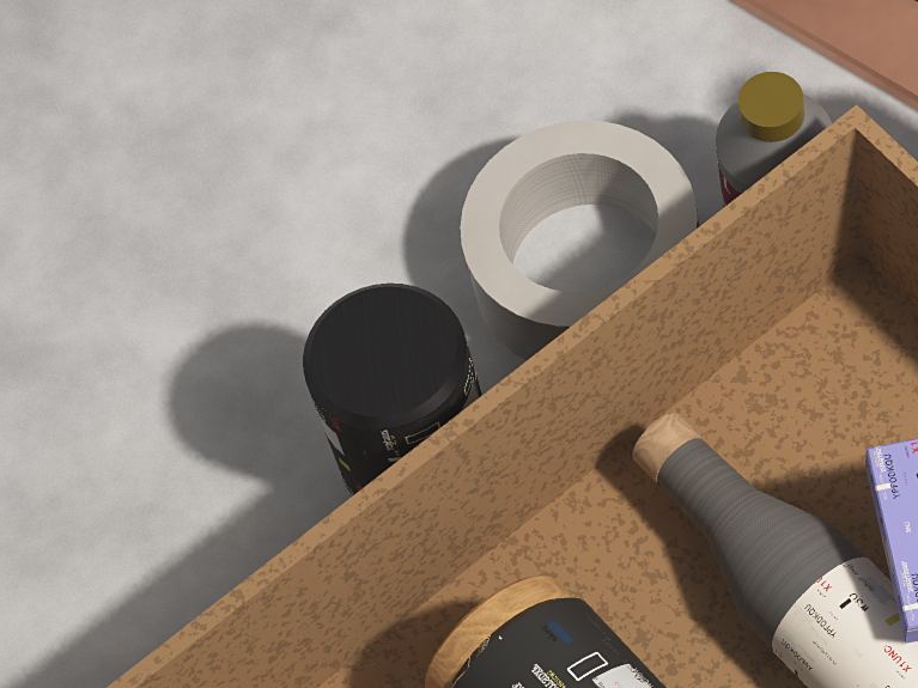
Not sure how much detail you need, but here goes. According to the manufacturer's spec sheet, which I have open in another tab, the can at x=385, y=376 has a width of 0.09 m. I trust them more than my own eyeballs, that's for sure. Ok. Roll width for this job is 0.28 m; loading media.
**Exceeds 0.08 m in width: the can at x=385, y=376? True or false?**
true

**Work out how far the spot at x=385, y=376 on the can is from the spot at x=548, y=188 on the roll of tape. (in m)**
0.22

